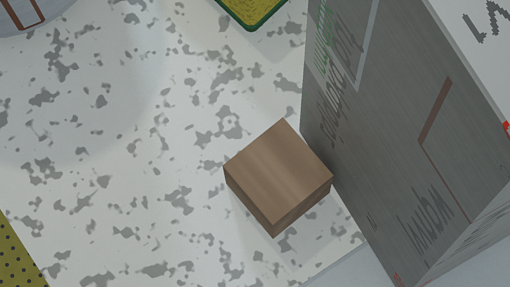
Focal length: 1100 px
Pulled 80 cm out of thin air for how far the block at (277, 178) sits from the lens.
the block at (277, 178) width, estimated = 3 cm.
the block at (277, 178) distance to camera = 37 cm.
